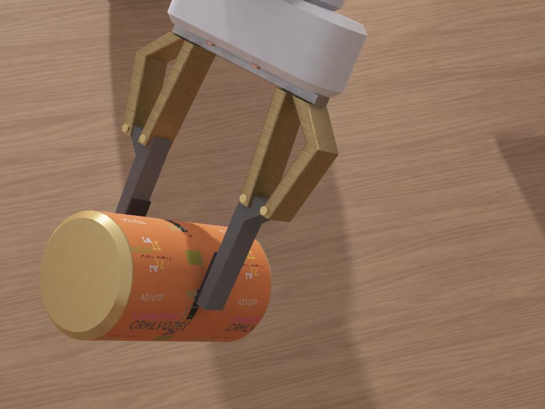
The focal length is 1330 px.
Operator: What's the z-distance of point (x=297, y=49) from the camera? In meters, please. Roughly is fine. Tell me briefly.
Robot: Around 0.65 meters.
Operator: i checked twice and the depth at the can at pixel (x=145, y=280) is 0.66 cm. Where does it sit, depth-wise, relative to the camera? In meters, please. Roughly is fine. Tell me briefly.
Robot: That 0.66 cm doesn't fit this picture. I'd estimate 0.66 meters.
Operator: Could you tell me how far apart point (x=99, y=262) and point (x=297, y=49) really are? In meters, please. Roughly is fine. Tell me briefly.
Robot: roughly 0.15 meters
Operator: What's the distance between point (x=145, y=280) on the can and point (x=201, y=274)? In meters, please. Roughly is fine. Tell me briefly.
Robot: That's roughly 0.04 meters.
